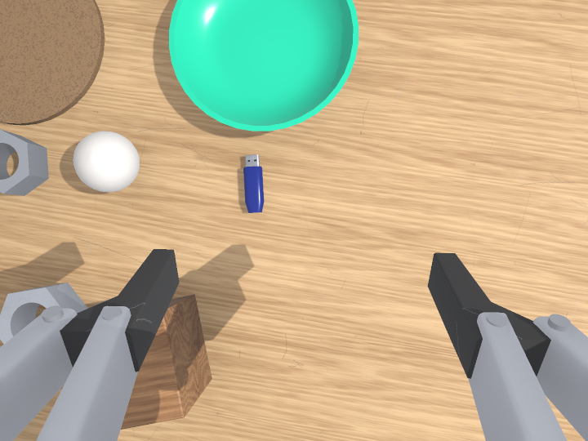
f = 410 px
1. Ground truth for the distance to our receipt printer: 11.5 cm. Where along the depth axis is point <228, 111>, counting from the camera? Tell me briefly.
The camera sees point <228, 111> at a depth of 22.9 cm.
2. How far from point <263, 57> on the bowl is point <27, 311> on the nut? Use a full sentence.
As the crow flies, point <27, 311> on the nut to point <263, 57> on the bowl is 20.2 cm.
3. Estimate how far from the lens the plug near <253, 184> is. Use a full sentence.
The distance from the camera to the plug near <253, 184> is 23.2 cm.
